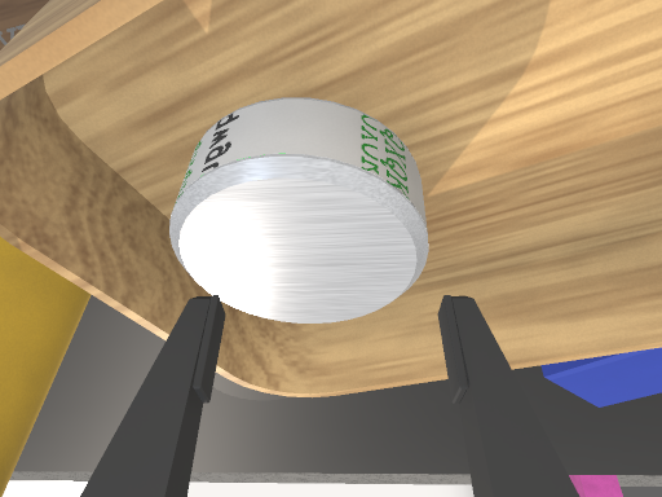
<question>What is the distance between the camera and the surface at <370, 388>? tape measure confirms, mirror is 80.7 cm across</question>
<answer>20.4 cm</answer>
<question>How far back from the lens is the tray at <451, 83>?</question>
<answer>13.5 cm</answer>
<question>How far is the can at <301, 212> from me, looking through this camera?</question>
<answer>13 cm</answer>
